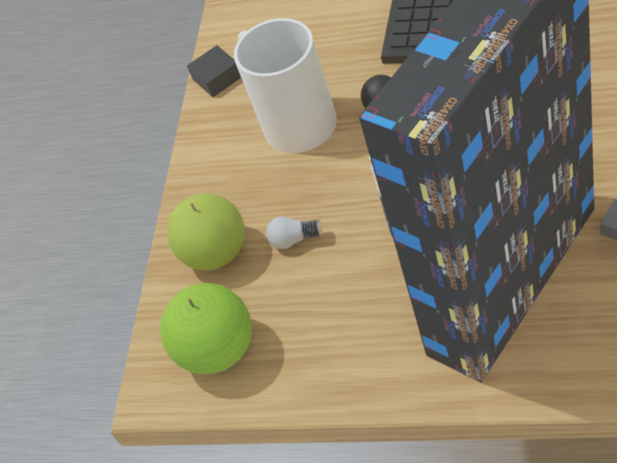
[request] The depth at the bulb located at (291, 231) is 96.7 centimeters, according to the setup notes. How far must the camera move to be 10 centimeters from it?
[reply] 86.7 centimeters.
